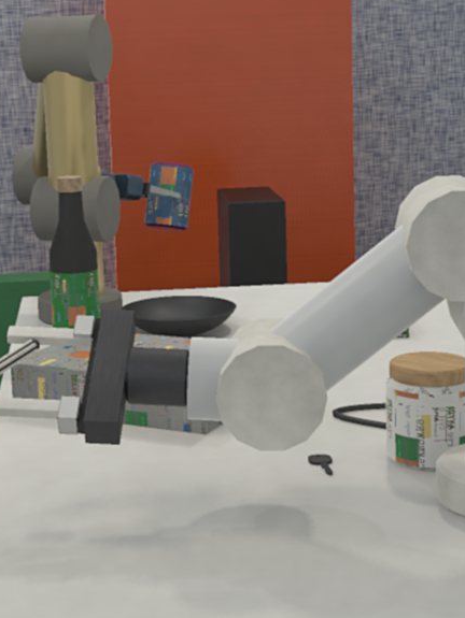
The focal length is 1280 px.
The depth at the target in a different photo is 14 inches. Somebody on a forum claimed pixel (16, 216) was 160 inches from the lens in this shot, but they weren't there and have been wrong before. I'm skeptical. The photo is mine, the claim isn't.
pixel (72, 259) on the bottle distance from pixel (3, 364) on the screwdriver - 18 inches.
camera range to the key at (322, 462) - 48 inches.
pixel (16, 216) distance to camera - 152 inches.
